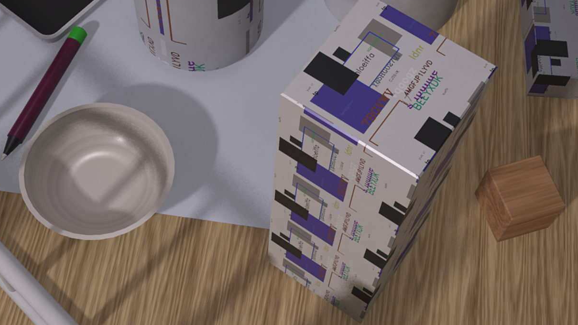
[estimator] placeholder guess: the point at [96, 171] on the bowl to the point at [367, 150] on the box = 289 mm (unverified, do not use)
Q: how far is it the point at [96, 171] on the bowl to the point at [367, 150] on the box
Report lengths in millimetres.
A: About 247 mm, straight-line.
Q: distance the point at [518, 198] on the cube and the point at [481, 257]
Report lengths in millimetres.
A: The distance is about 45 mm.
